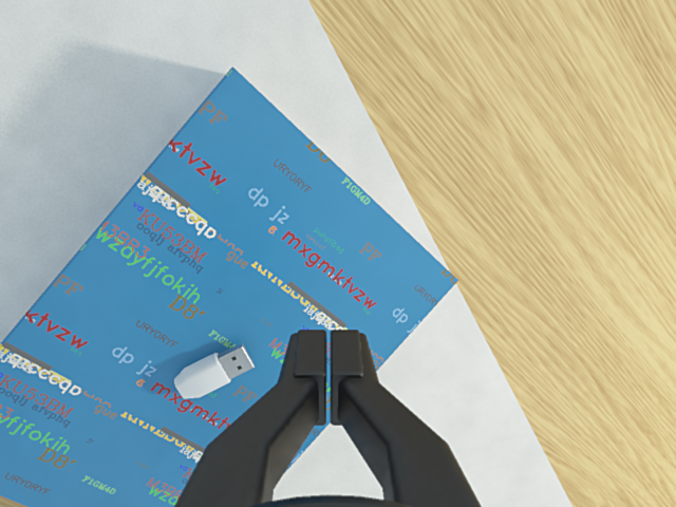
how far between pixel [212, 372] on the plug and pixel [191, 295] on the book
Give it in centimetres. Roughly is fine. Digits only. 4
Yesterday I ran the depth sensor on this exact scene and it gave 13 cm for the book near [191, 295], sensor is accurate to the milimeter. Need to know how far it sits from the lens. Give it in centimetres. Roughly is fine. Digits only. 13
